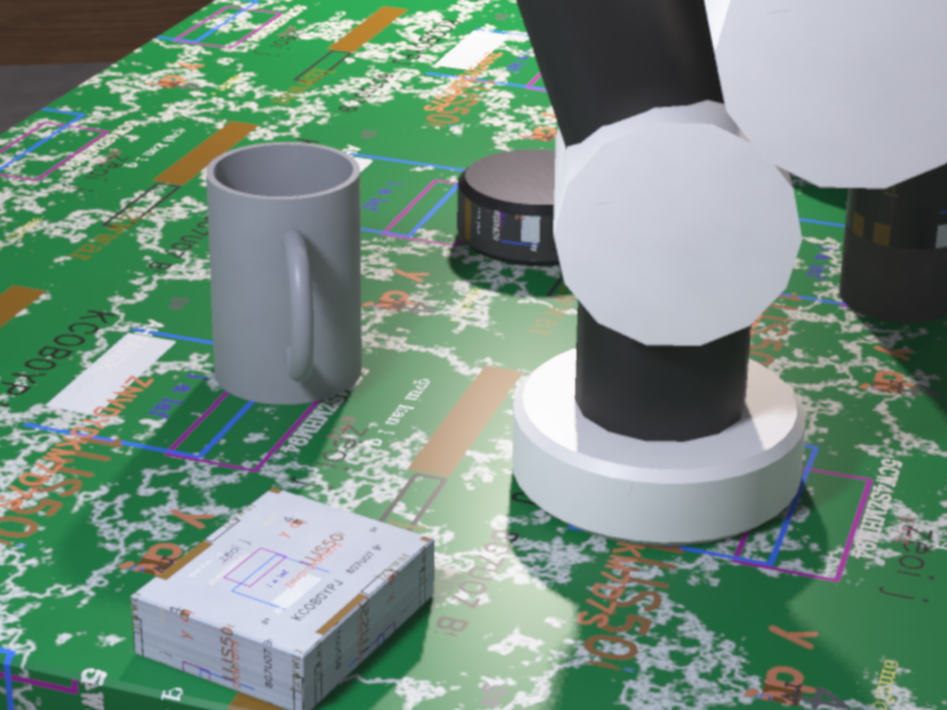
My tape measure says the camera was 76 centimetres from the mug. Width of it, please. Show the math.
Distance = 76.0 cm (given)
Opposite edges: (211, 274), (359, 272)
Size in pixels = sqrt((359 - 211)**2 + (274 - 272)**2) = 148 px
Focal length ~ 2050 px
Real size = distance * size in pixels / focal length = 76.0 * 148 / 2050 = 5.5 cm
